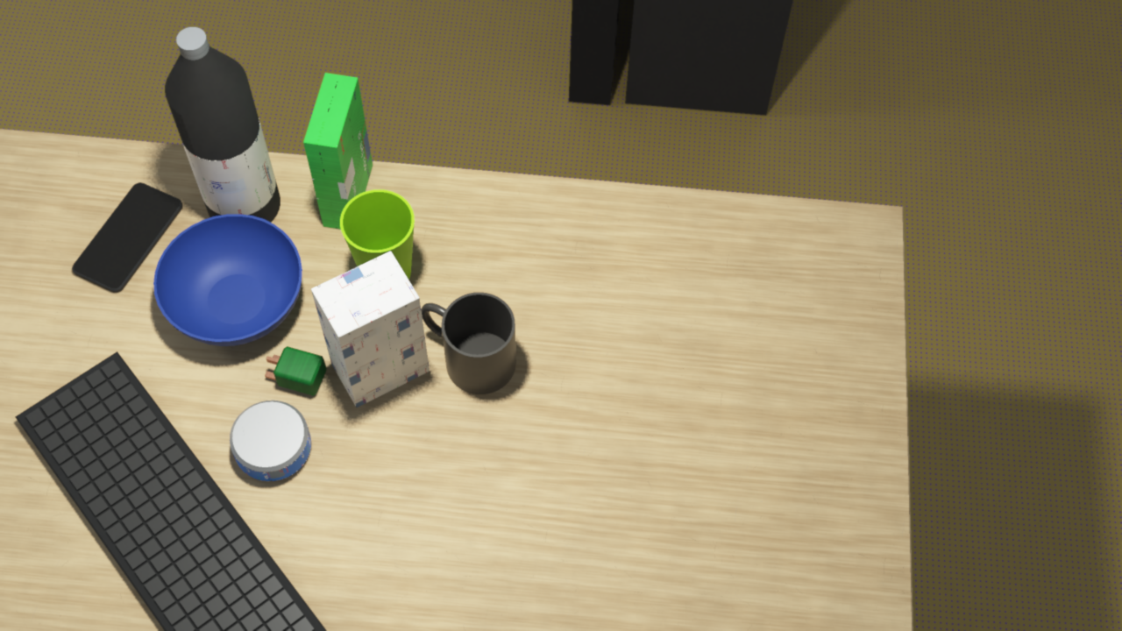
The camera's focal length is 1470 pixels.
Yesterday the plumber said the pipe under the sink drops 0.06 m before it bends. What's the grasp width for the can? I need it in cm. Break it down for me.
Depth ≈ 158.5 cm
Opposite edges: (232, 453), (308, 428)
Span in pixels = √((308 − 232)² + (453 − 428)²) = 80 px
Physical span = depth × span in pixels / focal length = 158.5 × 80 / 1470 = 8.6 cm
